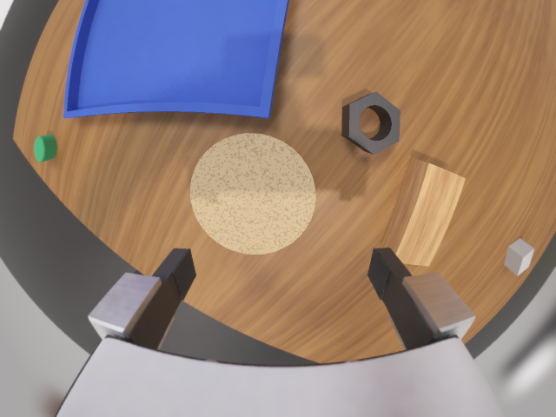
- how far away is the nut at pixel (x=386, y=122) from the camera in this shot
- 139 millimetres
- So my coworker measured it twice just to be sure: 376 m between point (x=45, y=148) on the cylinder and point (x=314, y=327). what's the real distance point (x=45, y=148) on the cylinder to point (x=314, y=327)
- 376 m can't be right. It looks like about 376 millimetres.
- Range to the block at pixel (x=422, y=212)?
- 145 millimetres
